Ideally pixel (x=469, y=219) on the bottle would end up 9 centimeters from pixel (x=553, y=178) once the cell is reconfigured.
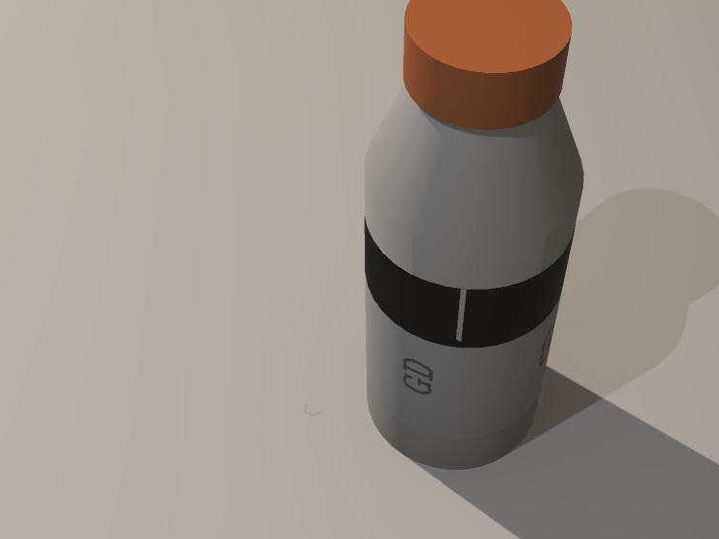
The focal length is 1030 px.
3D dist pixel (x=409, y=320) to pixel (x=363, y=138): 13 centimeters
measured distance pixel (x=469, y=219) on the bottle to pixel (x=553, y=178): 2 centimeters
